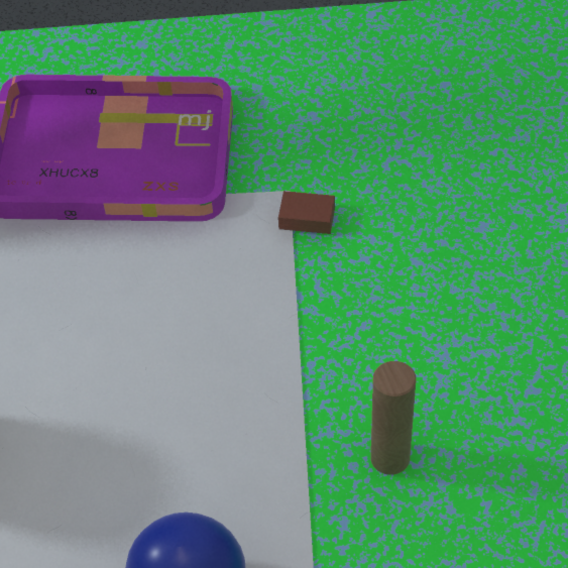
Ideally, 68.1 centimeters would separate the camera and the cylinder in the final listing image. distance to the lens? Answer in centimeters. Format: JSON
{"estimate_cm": 73.8}
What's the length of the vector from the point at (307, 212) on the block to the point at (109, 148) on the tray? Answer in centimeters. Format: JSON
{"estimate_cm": 15.9}
